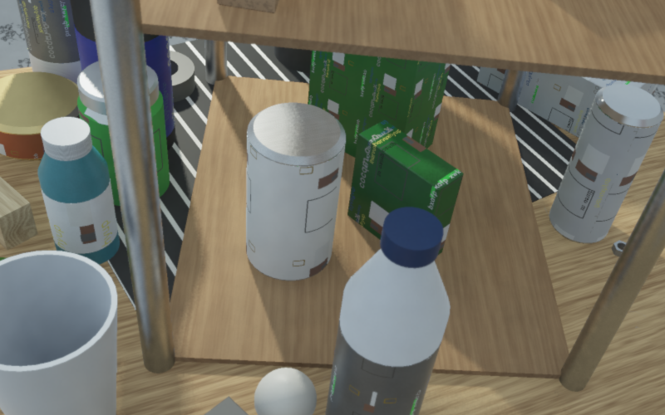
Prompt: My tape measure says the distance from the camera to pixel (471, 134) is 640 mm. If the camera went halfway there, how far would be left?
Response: 320 mm

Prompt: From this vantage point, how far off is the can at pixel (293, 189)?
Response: 447 mm

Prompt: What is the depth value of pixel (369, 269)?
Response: 345 mm

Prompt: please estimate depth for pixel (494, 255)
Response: 540 mm

